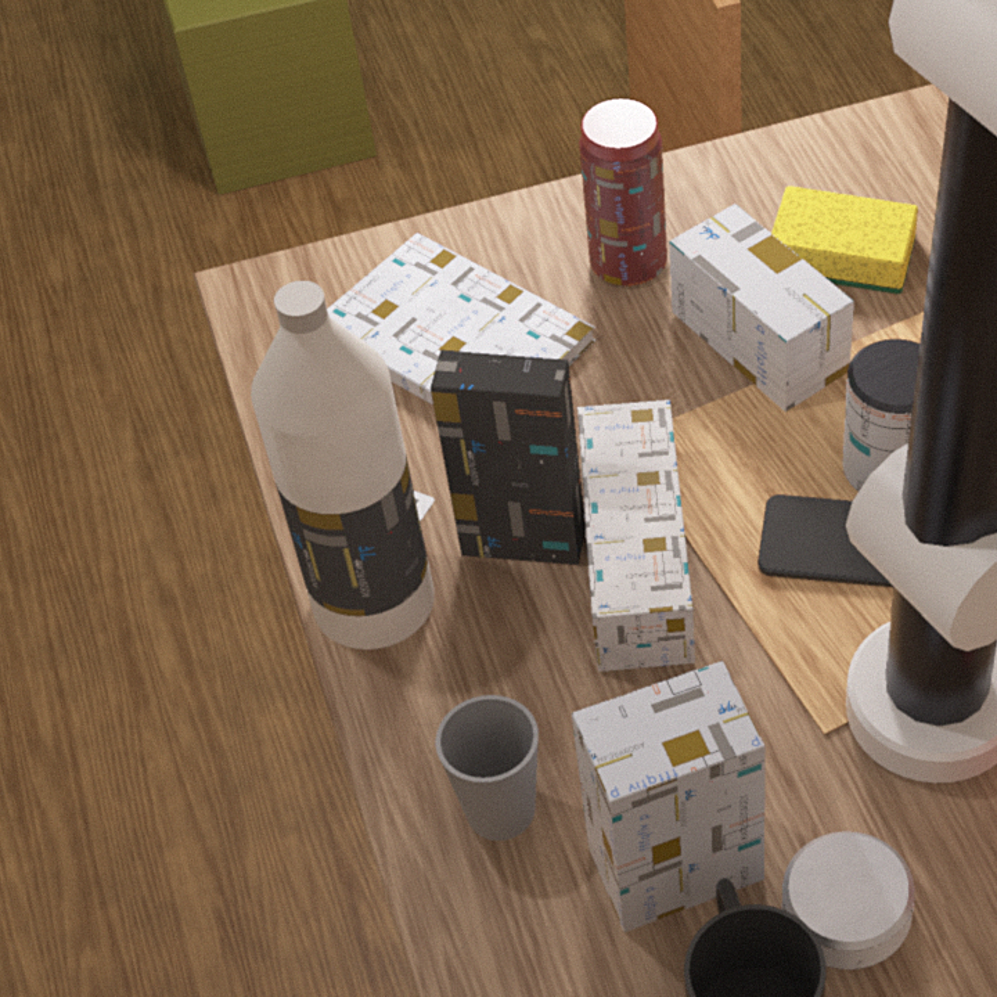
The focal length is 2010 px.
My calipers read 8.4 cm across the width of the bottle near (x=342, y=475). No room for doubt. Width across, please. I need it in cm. 8.4 cm
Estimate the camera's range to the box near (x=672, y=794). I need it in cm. 119 cm
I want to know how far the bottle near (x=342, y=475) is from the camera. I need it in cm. 128.6 cm
